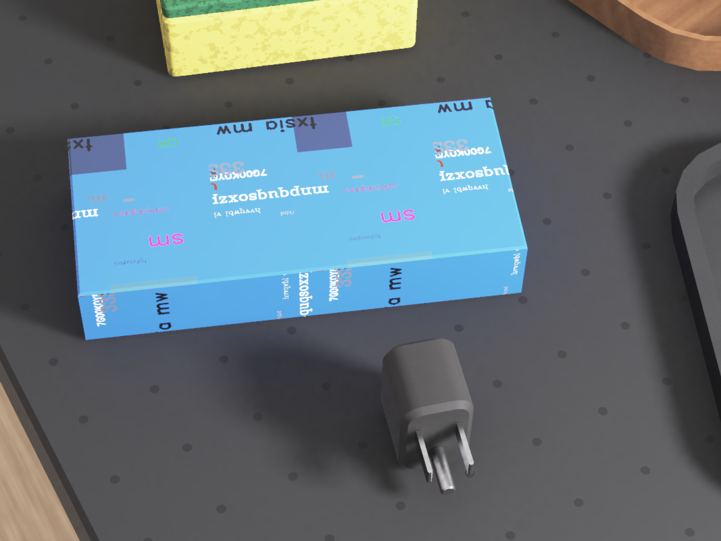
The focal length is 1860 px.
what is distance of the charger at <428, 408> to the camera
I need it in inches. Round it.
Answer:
22
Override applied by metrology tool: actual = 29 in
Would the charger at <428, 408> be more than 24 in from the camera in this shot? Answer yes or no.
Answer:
Yes.
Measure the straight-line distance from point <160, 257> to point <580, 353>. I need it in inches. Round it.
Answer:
7
